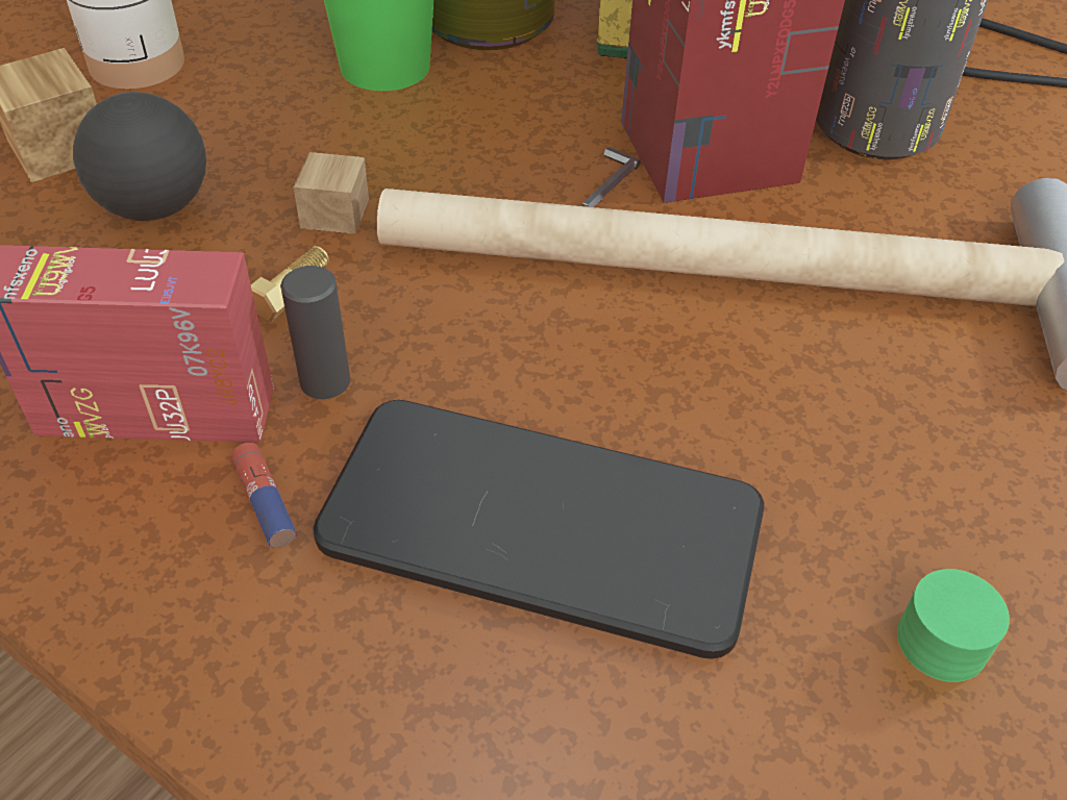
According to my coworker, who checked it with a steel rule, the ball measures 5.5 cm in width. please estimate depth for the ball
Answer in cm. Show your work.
Real span ≈ 5.5 cm (your figure)
Edge pixels: (73, 156), (205, 156)
Apparent span = 205 - 73 = 132 px
Focal length ≈ 1110 px
Distance from the camera = focal length * real span / apparent span = 1110 * 5.5 / 132 = 46.2 cm
